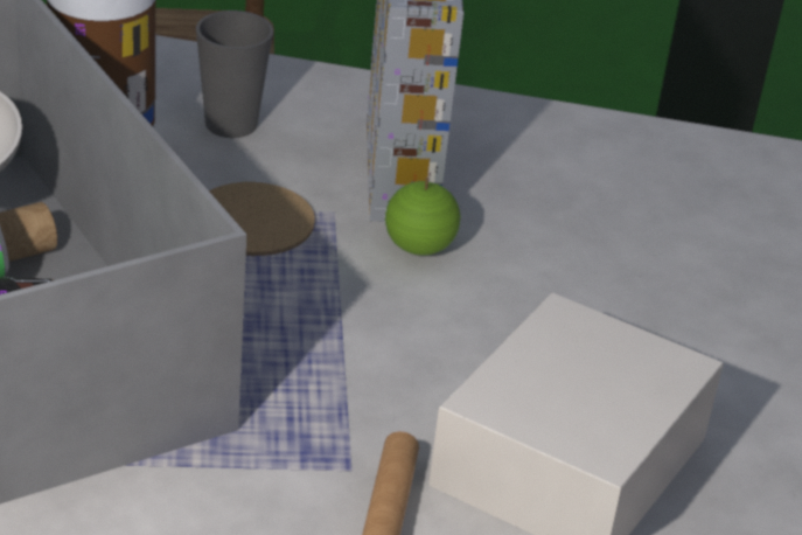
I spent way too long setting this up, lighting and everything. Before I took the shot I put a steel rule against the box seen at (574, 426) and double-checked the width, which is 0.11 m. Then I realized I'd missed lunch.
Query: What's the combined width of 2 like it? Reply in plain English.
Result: Going by the figure you gave, it's 0.22 m.
